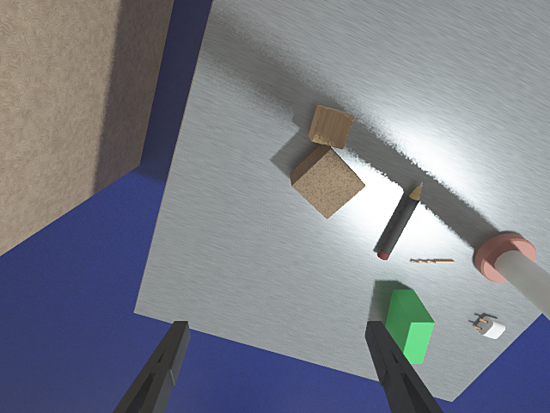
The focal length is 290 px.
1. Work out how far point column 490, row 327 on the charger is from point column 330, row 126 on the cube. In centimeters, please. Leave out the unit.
50.4
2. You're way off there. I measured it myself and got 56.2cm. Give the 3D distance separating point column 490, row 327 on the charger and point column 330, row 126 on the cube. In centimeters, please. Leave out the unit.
56.2
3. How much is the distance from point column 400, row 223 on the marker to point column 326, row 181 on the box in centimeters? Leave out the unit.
17.8
